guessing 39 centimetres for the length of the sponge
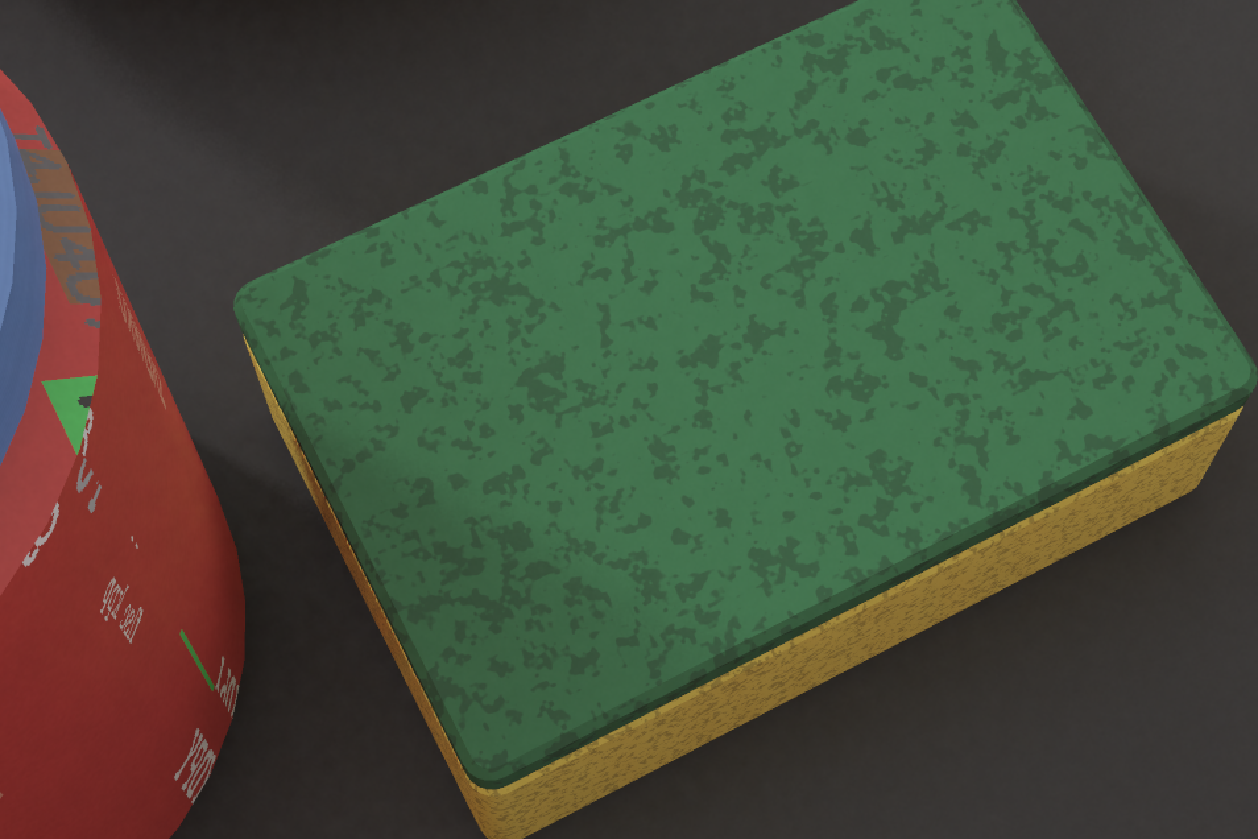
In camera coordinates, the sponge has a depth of 28 centimetres.
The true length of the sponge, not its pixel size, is 10 centimetres.
